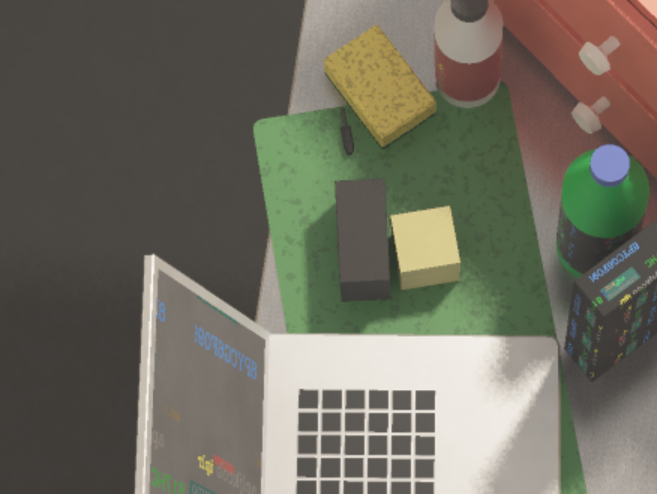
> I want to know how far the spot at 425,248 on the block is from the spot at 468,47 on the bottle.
0.17 metres.
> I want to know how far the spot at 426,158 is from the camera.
2.51 metres.
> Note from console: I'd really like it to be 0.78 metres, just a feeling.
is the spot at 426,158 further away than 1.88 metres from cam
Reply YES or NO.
YES.
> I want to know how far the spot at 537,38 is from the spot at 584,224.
0.21 metres.
